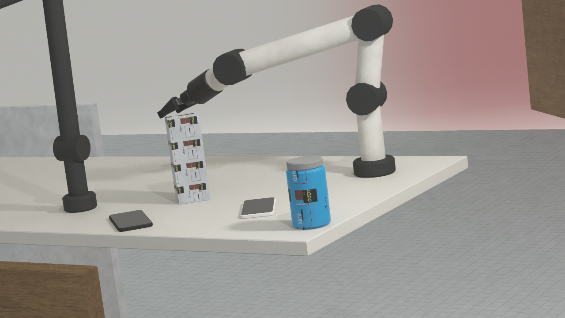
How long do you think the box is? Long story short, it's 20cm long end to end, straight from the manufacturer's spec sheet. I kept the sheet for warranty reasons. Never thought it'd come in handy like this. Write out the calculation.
Real size ≈ 20.0 cm (given)
So the length is 20.0 cm.
